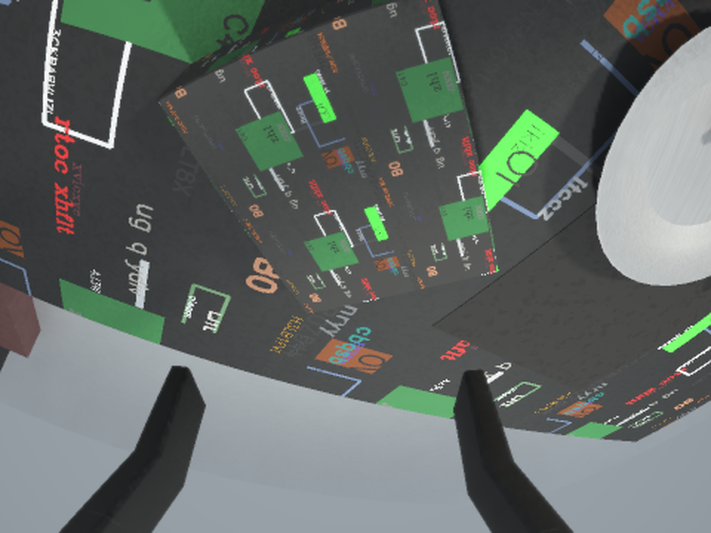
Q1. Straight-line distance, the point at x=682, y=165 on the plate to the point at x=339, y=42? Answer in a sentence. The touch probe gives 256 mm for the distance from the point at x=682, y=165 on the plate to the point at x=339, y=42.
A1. A straight line from the point at x=682, y=165 on the plate to the point at x=339, y=42 would be 256 mm long.

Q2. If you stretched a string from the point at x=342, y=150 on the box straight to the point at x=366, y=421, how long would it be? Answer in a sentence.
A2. Measured point to point, the point at x=342, y=150 on the box and the point at x=366, y=421 are 3101 mm apart.

